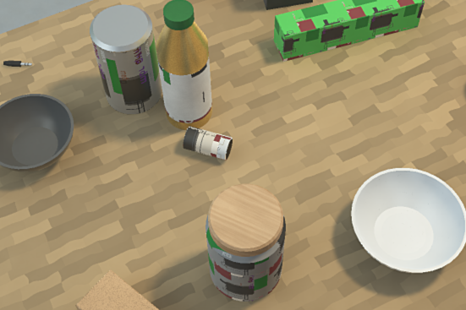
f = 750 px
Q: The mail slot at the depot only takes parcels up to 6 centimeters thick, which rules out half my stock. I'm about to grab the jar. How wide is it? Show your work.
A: Depth: about 67.3 cm
Endpoints: (207, 242), (283, 242)
Span in the image = 283 - 207 = 76 px
True span = depth * span in the image / focal length = 67.3 * 76 / 750 = 6.8 cm
